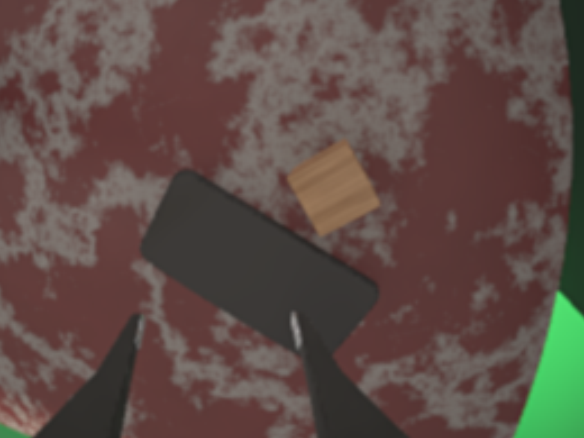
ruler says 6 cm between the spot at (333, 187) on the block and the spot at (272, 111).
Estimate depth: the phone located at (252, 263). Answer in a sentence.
The phone located at (252, 263) is at a depth of 24 cm.
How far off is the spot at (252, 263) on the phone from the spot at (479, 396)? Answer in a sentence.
Measured point to point, the spot at (252, 263) on the phone and the spot at (479, 396) are 20 cm apart.
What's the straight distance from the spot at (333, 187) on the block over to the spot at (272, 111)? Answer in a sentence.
The vector from the spot at (333, 187) on the block to the spot at (272, 111) has a length of 6 cm.
